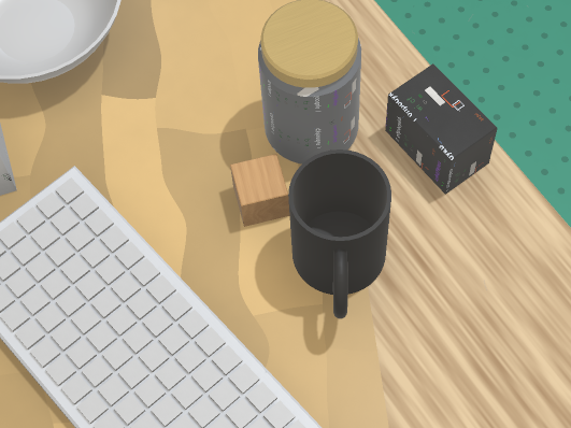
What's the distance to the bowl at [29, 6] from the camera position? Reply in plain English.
That's 104.1 centimeters.
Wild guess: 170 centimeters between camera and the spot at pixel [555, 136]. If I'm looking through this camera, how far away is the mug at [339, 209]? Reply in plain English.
93.9 centimeters, roughly.
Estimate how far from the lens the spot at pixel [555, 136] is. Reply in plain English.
174.2 centimeters, roughly.
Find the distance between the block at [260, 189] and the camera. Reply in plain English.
Estimated at 91.6 centimeters.
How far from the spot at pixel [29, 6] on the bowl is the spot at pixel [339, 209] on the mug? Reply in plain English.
Around 33.3 centimeters, point to point.
